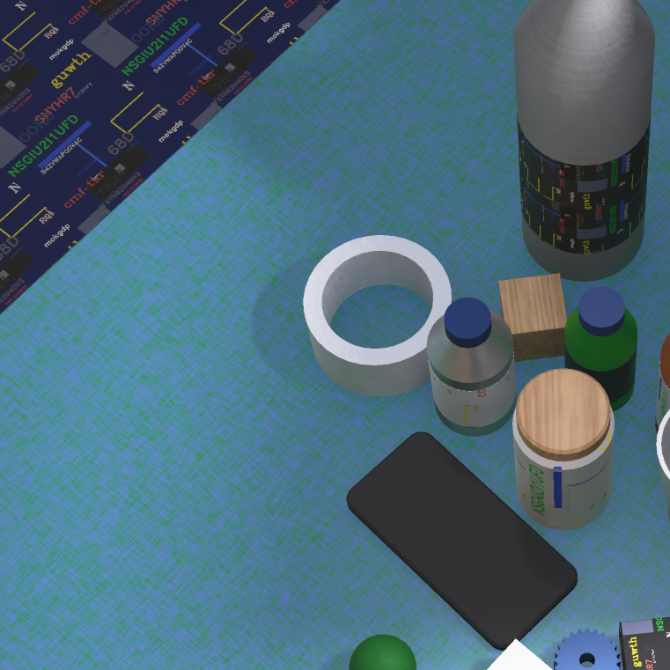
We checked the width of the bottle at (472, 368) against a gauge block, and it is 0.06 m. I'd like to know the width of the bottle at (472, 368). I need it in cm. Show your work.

Actual span ≈ 6.0 cm, as given
No estimate is needed, so the answer is 6.0 cm.
